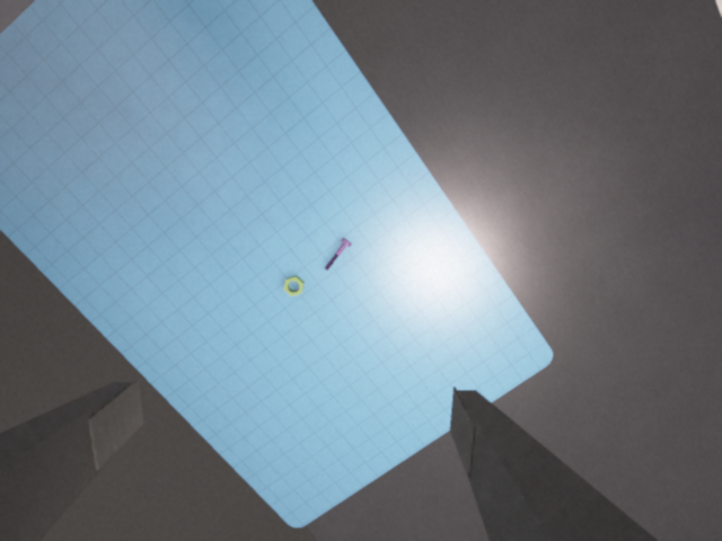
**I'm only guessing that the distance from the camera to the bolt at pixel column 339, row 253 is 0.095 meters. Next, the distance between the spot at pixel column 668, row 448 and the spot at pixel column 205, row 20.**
I'd say 0.708 meters.

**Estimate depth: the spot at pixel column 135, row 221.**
The spot at pixel column 135, row 221 sits about 0.354 meters away.

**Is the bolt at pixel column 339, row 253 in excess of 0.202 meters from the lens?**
yes

